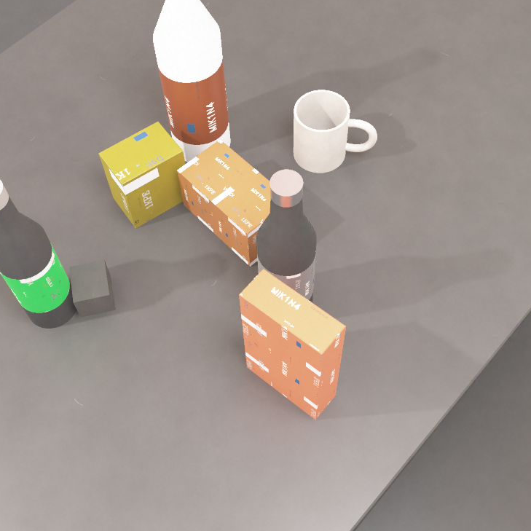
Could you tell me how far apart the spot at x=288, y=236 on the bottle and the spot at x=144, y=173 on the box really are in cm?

22.9 cm

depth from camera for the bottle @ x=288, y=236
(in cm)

71.8 cm

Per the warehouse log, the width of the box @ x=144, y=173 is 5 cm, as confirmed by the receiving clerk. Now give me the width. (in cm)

5 cm

